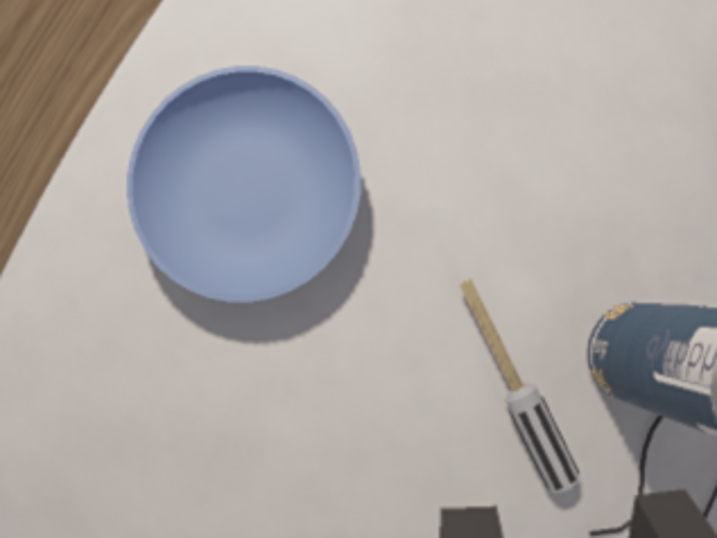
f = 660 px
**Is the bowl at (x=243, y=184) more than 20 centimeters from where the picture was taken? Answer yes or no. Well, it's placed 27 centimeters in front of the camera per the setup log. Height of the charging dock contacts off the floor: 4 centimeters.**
yes

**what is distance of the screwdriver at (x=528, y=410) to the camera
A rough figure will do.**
26 centimeters

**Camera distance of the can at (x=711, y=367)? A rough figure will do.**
17 centimeters

